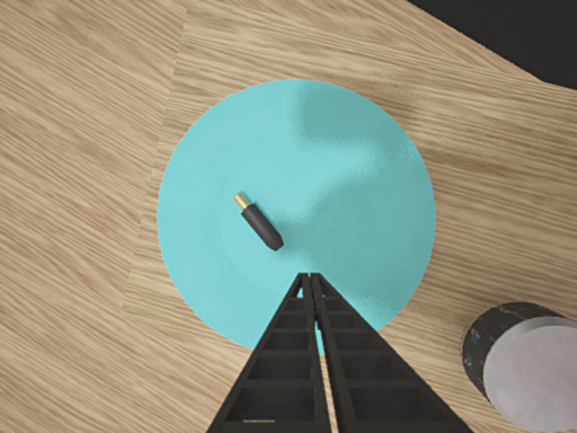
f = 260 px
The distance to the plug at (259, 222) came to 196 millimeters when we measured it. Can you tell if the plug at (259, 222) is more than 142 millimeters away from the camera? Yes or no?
yes
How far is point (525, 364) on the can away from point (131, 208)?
319 millimeters
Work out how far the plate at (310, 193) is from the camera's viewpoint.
206 millimeters
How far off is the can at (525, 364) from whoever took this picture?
176 millimeters
